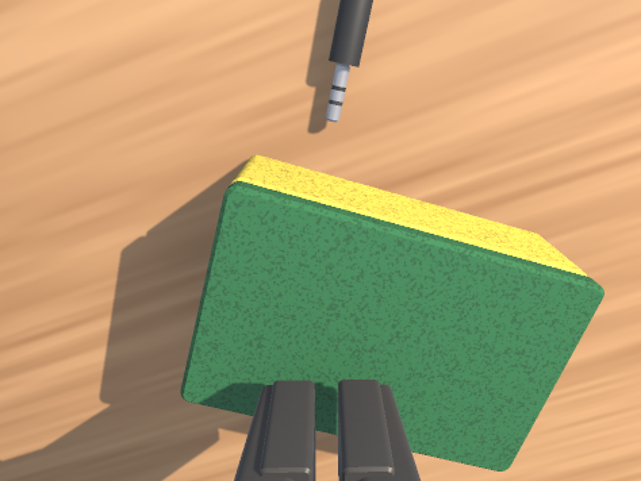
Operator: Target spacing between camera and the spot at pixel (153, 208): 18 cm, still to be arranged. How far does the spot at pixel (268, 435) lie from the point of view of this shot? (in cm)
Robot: about 8.6 cm
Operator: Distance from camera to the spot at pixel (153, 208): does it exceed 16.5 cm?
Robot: no
